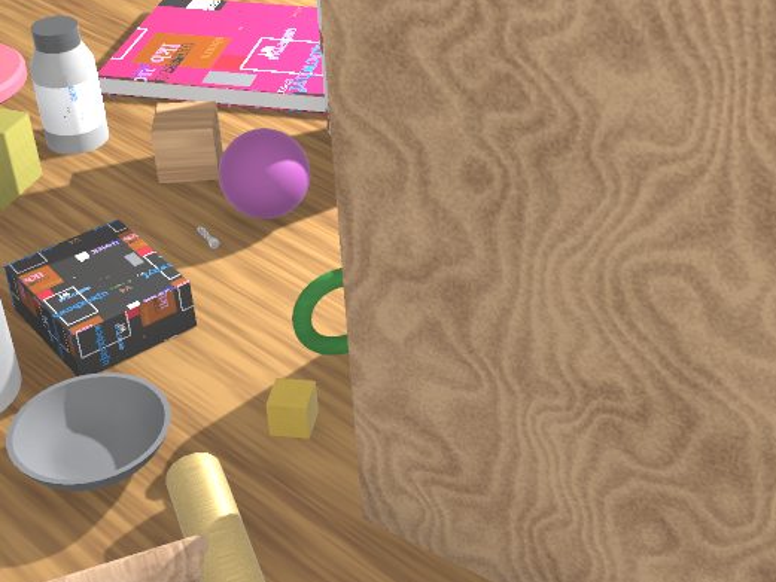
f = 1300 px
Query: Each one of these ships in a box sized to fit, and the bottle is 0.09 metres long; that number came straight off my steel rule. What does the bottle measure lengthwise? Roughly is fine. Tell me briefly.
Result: It's 0.09 metres, as stated.
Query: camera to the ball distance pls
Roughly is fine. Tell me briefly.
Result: 0.77 metres.
